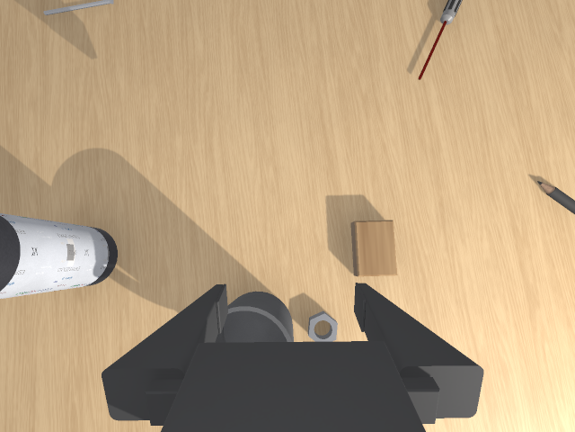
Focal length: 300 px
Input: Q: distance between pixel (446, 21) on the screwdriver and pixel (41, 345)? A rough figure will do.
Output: 53 cm
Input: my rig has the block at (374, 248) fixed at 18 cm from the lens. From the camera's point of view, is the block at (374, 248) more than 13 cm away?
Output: yes
